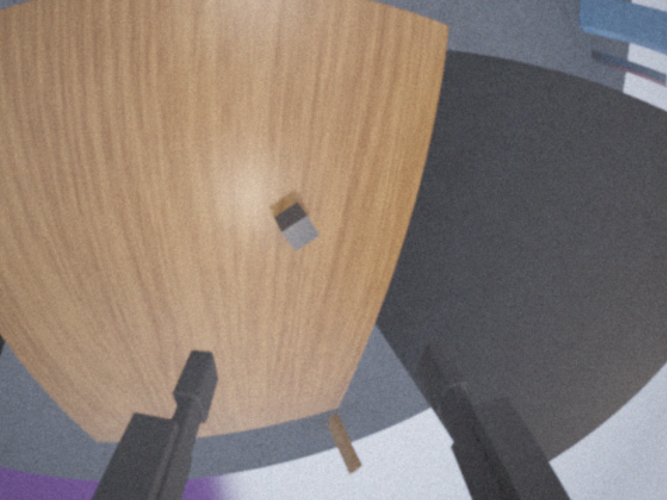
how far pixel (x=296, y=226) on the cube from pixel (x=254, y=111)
Approx. 5.8 inches.

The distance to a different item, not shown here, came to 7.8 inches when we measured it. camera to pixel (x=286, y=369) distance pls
Approx. 24.7 inches.

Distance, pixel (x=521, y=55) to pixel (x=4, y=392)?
Approx. 167.5 inches.

